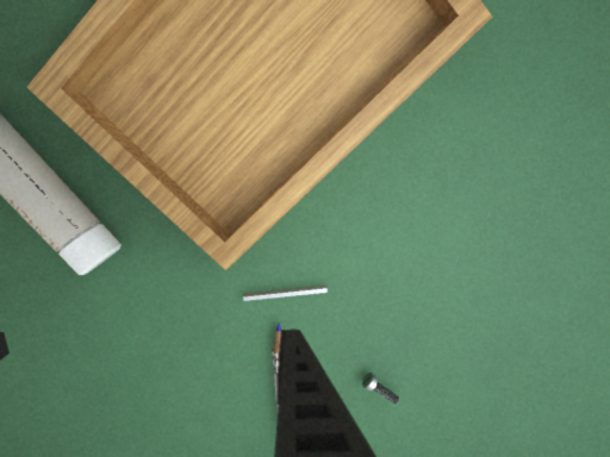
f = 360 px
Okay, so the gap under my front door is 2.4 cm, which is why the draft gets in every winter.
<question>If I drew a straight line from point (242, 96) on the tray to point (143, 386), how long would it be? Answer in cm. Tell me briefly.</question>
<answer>Around 13.9 cm.</answer>
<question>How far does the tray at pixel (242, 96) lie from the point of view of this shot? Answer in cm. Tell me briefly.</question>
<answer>It's roughly 13.5 cm from the lens.</answer>
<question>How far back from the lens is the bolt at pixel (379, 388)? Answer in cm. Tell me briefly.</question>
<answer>Maybe 16.5 cm.</answer>
